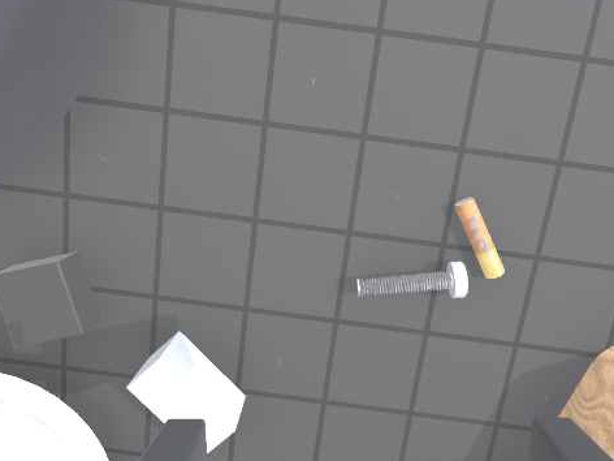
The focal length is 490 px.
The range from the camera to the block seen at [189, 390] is 24.9 cm.
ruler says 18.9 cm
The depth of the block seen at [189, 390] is 18.9 cm.
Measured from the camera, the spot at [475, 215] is 18.9 cm away.
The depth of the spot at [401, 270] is 20.3 cm.
